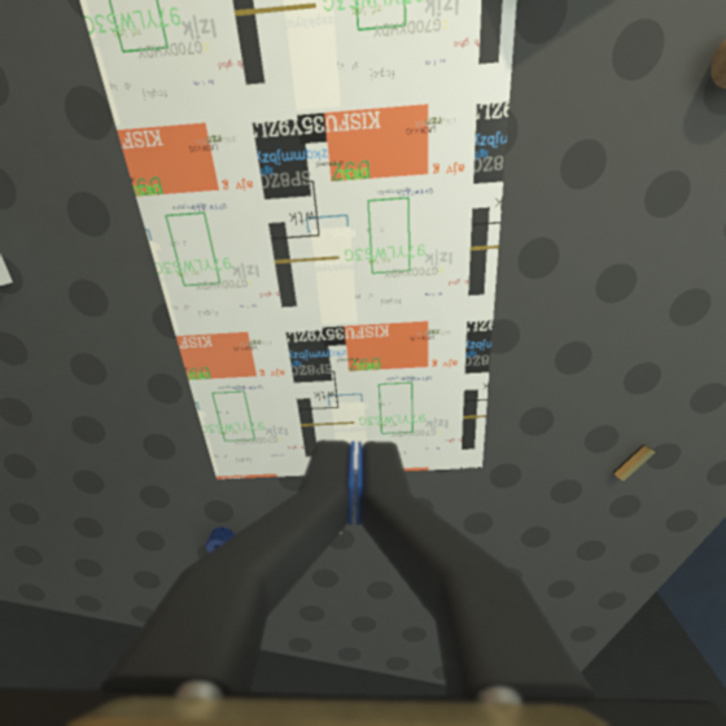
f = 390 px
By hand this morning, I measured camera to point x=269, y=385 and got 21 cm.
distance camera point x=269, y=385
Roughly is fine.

21 cm

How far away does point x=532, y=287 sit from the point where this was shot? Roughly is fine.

19 cm

